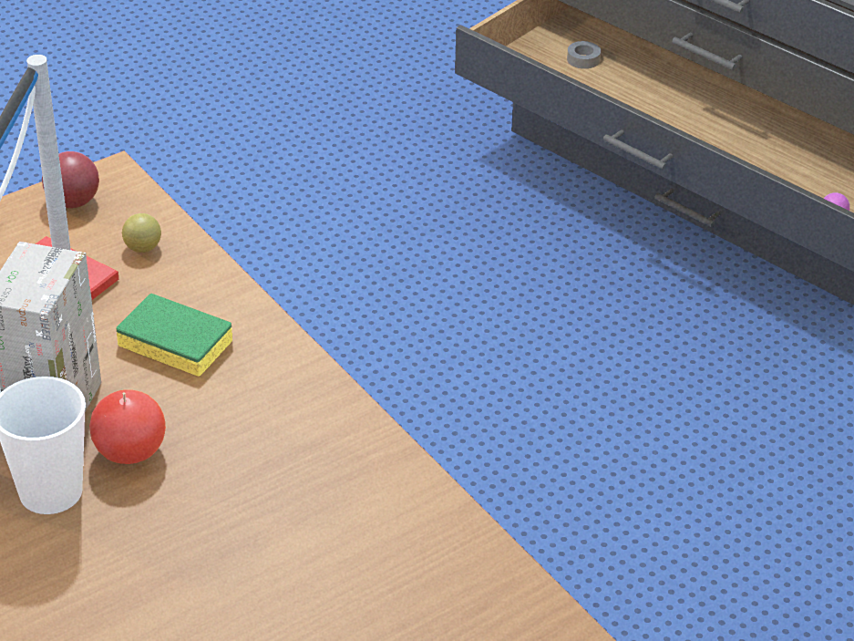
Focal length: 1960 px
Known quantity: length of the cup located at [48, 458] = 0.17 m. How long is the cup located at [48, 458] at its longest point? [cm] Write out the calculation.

Real span = 17.0 cm (your figure)
No estimate is needed, so the answer is 17.0 cm.
